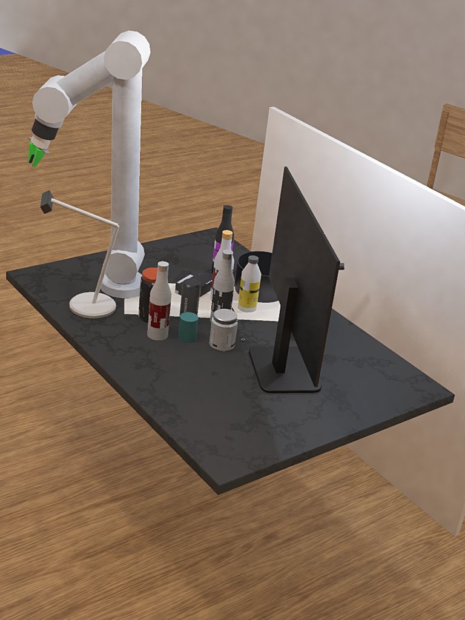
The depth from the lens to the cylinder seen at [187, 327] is 2.8 metres.
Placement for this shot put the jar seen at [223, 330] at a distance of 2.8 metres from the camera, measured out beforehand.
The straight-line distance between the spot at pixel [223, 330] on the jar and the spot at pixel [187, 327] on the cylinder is 0.1 metres.
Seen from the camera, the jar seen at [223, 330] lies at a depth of 2.8 metres.
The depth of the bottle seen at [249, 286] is 3 metres.
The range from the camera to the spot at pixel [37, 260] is 4.5 metres.
